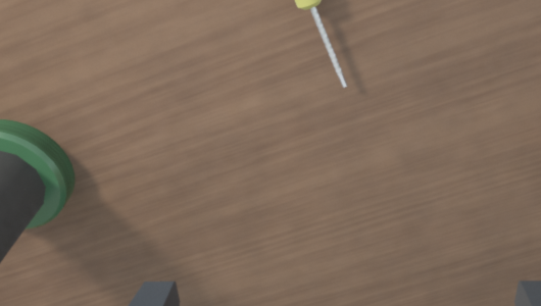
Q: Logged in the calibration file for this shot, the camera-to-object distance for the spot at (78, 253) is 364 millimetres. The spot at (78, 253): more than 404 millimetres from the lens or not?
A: Nope
